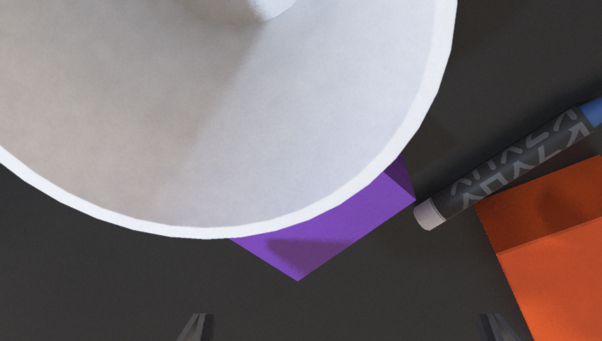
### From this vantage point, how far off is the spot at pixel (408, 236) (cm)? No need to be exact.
21

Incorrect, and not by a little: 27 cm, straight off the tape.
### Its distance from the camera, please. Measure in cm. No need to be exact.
27

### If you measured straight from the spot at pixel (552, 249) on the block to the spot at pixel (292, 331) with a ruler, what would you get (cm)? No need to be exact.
17

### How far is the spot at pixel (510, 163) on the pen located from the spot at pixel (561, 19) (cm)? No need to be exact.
7

